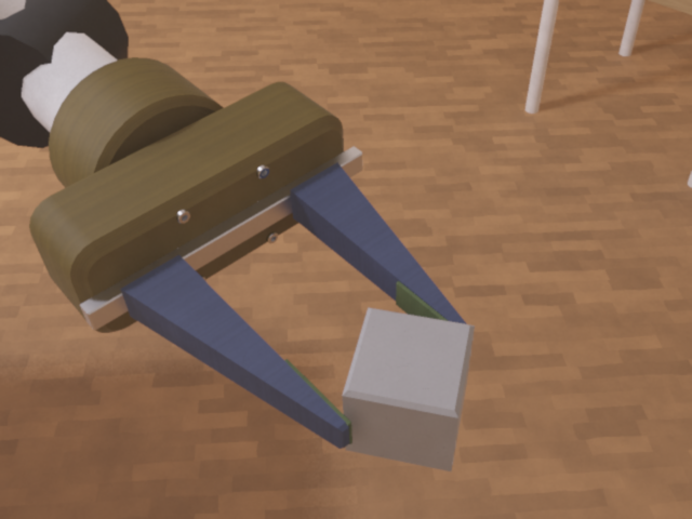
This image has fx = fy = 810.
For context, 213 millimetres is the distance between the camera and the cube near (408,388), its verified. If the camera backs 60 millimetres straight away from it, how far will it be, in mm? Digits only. 273
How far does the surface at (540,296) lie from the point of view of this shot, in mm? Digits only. 1229
